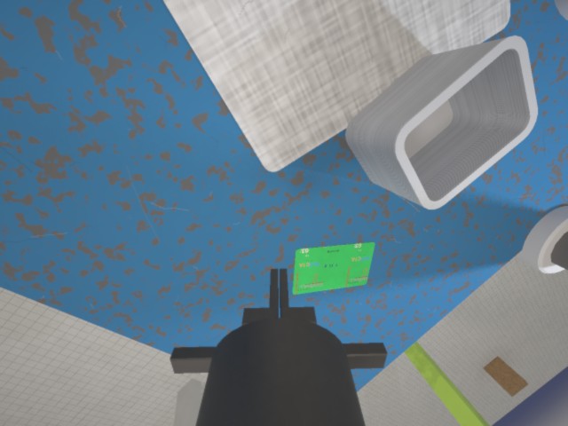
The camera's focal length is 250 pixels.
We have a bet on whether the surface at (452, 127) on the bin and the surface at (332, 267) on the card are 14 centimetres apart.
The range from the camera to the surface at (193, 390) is 135.3 centimetres.
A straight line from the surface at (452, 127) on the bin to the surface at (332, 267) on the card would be 16.7 centimetres long.
